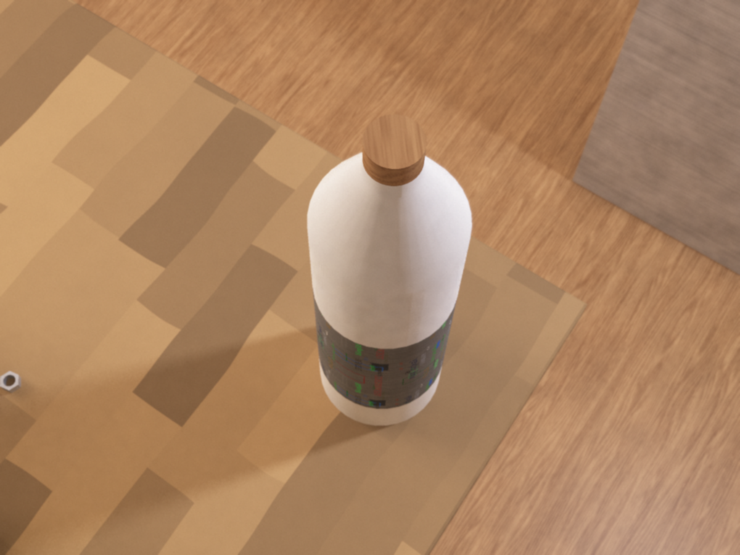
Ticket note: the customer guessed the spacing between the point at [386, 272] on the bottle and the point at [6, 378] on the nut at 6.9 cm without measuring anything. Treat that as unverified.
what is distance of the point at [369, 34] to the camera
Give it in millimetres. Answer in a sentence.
Along the camera's viewing axis, the point at [369, 34] is 2052 millimeters out.
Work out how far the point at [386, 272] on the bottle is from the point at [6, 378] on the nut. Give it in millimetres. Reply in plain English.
Straight-line distance, the point at [386, 272] on the bottle to the point at [6, 378] on the nut: 363 millimeters.
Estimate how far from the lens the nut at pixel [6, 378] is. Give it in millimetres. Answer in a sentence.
The depth at the nut at pixel [6, 378] is 760 millimeters.
